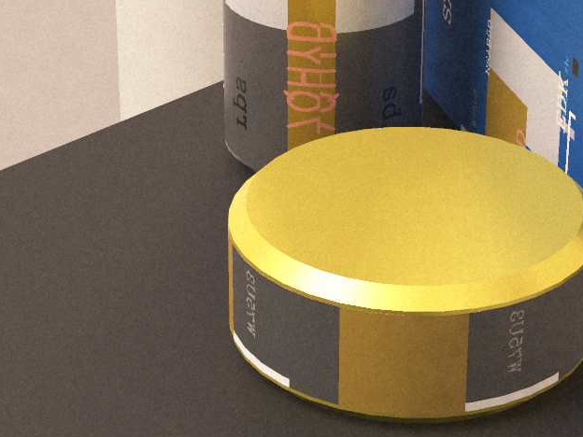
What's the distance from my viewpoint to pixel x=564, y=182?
54.8 centimetres
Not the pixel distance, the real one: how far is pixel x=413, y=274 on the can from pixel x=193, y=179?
12.8 centimetres
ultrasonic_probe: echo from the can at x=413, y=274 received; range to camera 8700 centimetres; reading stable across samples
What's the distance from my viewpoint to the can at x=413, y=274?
8700 centimetres can't be right. It looks like about 51.1 centimetres.
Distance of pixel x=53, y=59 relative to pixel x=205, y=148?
310 centimetres
